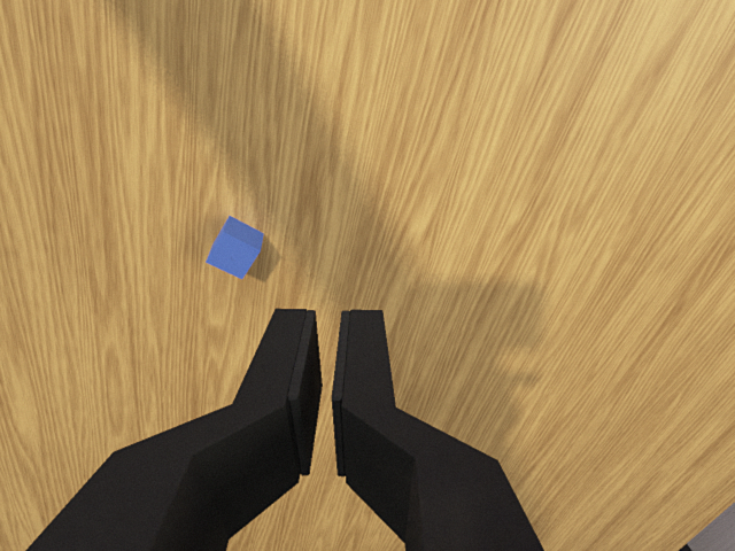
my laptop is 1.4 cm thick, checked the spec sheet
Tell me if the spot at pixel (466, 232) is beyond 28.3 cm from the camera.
no

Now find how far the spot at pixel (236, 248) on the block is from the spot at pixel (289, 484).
Around 14.5 cm.

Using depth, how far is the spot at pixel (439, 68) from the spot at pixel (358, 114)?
Estimated: 4.2 cm.

